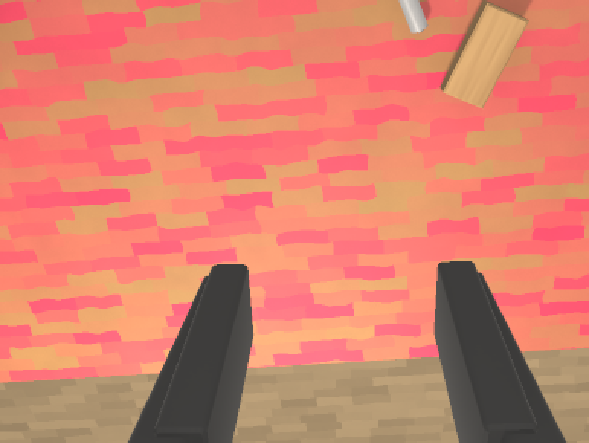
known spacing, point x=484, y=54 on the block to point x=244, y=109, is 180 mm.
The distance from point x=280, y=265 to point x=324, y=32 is 198 mm.
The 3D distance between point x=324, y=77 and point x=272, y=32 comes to 49 mm.
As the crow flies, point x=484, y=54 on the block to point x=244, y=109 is 180 mm.
